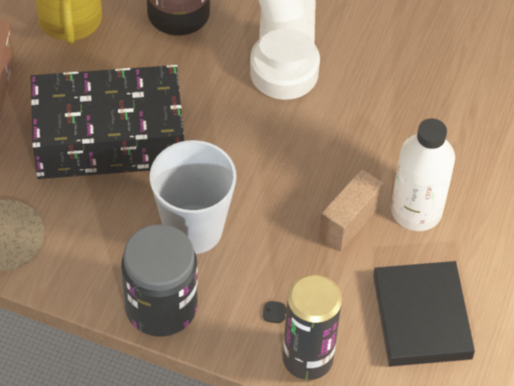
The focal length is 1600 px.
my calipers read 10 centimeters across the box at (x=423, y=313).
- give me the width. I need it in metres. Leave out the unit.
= 0.1
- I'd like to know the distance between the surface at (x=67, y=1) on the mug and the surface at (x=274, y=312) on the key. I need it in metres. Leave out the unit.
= 0.47
